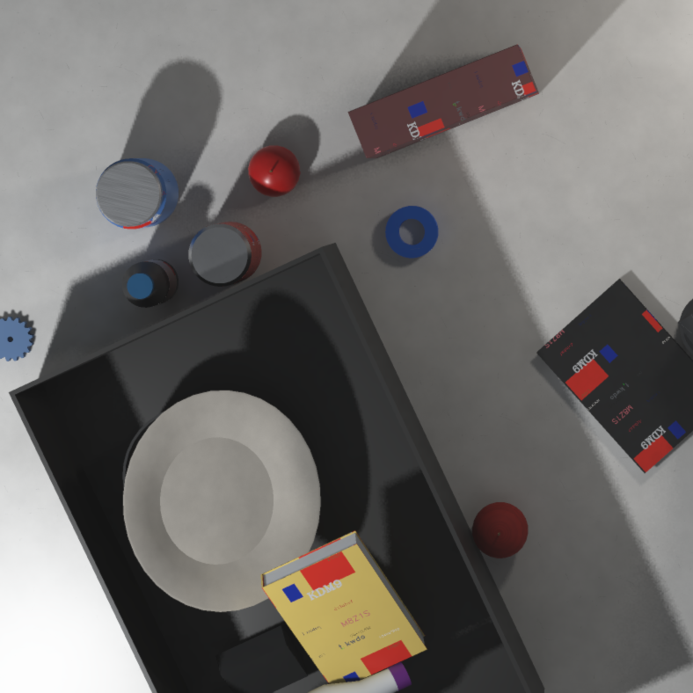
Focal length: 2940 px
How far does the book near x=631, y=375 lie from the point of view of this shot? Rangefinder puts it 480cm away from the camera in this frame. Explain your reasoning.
Distance = 480.0 cm (as stated)
No estimate is needed, so the answer is 480.0 cm.
